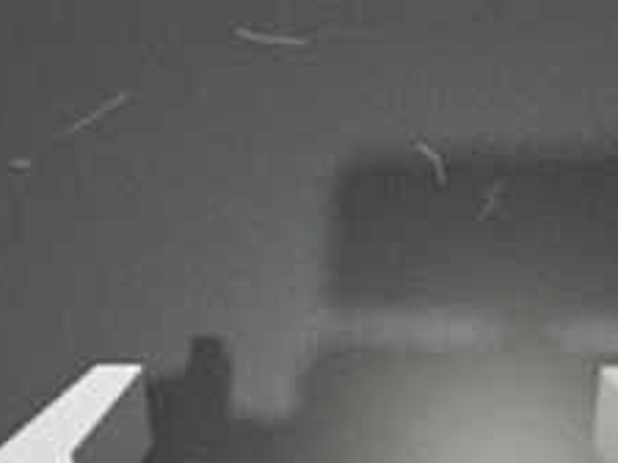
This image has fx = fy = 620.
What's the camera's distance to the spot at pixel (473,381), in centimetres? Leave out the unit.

12.5

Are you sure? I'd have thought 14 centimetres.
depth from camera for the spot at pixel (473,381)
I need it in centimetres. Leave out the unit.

12.5

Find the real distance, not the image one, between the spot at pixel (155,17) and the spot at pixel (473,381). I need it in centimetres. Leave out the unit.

13.7

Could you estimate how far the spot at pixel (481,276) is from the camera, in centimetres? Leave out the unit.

13.2

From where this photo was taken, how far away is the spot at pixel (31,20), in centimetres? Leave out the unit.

20.6

